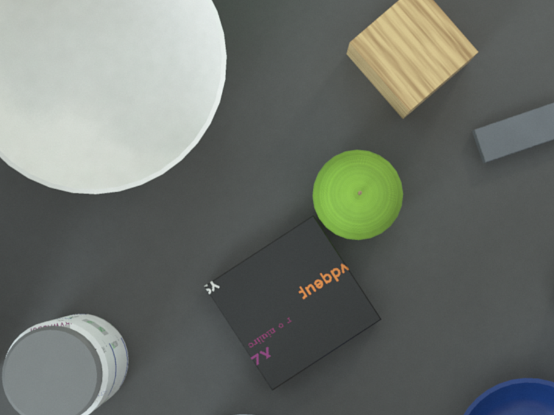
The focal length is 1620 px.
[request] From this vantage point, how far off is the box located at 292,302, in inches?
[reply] 43.1 inches
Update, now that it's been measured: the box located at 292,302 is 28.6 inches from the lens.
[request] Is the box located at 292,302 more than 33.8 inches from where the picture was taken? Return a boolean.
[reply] false
